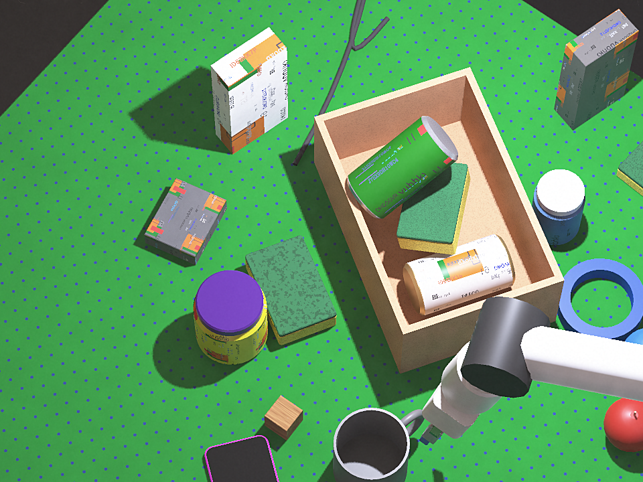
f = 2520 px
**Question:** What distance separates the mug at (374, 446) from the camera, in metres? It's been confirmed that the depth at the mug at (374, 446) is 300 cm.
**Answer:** The mug at (374, 446) is at a depth of 3 metres.

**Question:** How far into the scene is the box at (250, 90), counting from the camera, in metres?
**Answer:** The z-distance from the camera to the box at (250, 90) is 3.06 metres.

